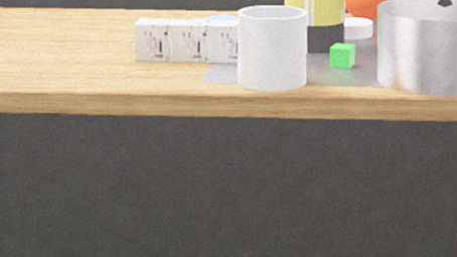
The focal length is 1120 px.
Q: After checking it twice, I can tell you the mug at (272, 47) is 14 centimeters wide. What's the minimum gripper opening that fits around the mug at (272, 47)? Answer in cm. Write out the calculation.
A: Actual size = 14.0 cm (your figure)
There's nothing to calculate: the width is 14.0 cm.
